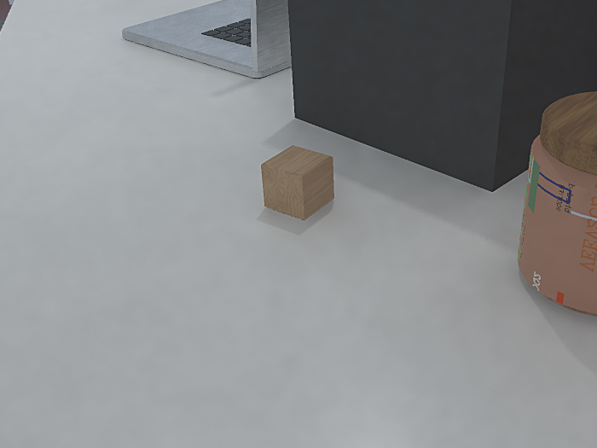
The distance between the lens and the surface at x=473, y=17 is 0.438m.
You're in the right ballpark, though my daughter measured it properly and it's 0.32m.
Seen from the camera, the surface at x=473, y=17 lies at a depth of 0.32m.
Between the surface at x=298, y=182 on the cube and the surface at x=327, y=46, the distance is 0.108m.
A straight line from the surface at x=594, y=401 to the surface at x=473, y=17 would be 0.177m long.
